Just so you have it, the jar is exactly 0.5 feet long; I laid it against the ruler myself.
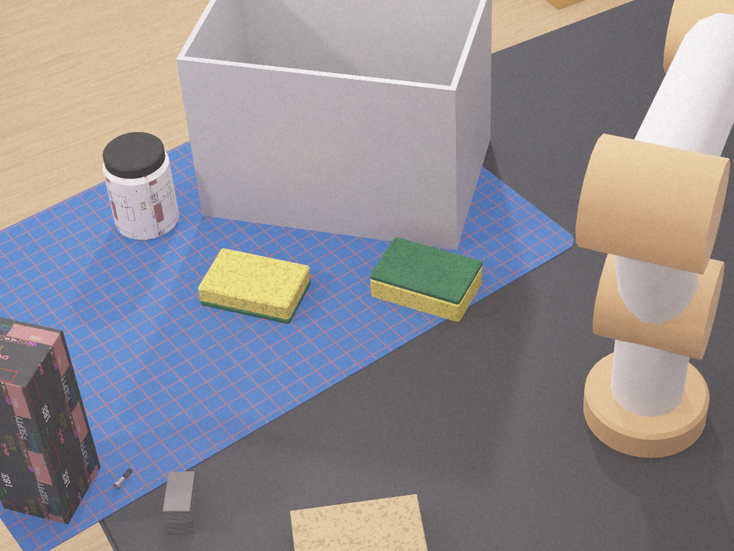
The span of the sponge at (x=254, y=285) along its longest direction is 0.4 feet.
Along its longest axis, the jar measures 0.5 feet.
